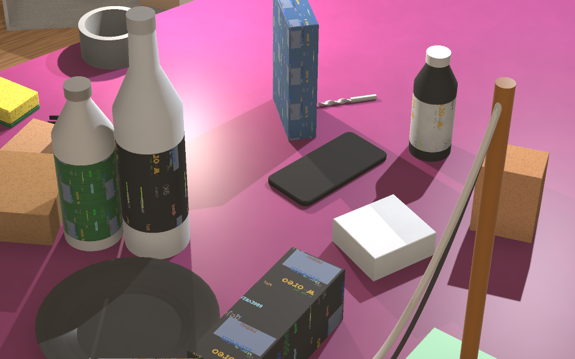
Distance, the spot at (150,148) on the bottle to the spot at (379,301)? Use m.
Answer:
0.3
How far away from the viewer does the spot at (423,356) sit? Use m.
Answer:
1.27
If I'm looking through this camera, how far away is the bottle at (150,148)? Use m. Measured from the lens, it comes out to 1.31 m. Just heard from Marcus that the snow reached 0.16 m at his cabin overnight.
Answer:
1.31
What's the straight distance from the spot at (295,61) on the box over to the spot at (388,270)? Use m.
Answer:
0.3
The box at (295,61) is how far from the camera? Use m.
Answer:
1.52
